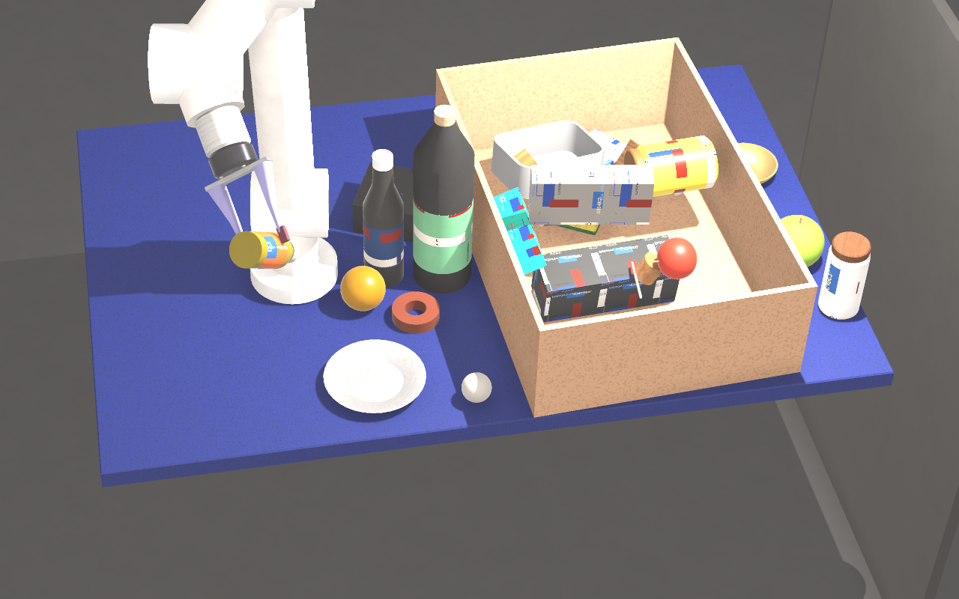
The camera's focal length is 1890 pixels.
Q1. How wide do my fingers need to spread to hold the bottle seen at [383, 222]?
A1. 0.06m.

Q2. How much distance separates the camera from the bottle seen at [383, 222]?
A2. 2.74m.

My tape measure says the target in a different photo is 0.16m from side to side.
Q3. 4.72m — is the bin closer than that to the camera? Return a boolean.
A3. True

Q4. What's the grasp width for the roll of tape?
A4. 0.07m.

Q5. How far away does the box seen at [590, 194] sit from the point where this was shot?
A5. 2.72m.

